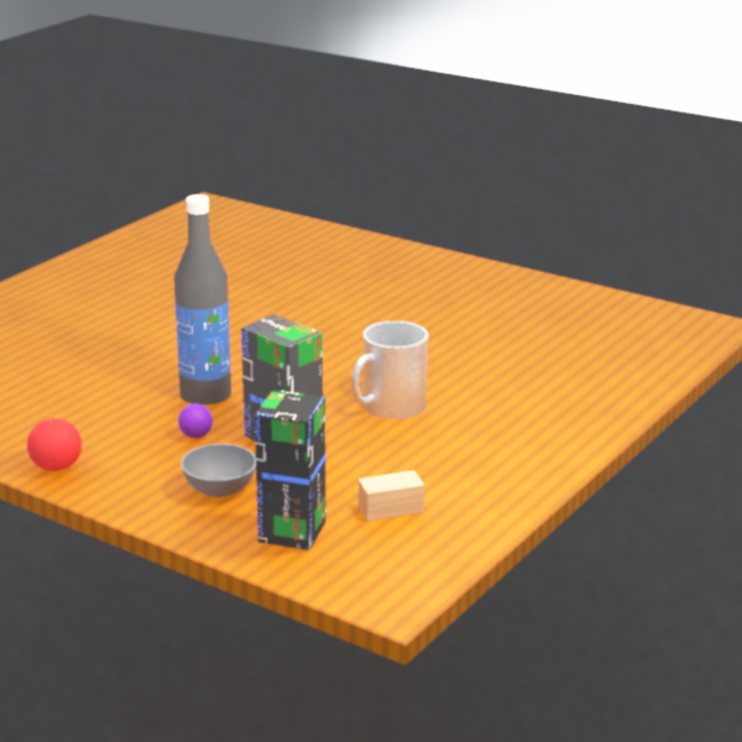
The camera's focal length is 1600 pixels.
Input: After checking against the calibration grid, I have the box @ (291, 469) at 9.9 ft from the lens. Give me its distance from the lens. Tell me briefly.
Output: The depth is 9.9 ft.
